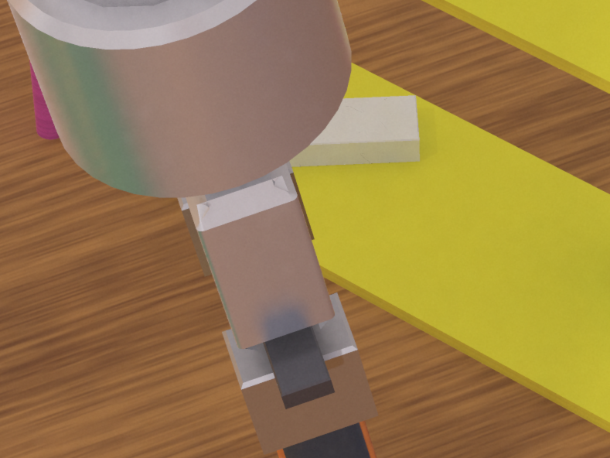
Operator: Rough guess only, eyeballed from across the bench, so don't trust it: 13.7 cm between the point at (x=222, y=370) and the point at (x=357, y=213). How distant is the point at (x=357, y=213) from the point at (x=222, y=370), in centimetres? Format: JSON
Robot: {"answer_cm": 16.6}
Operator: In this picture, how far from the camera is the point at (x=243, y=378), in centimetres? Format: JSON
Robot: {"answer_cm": 99.4}
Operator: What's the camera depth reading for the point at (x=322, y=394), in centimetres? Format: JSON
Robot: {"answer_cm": 98.3}
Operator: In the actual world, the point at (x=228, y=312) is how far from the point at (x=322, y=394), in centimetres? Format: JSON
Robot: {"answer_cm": 3.1}
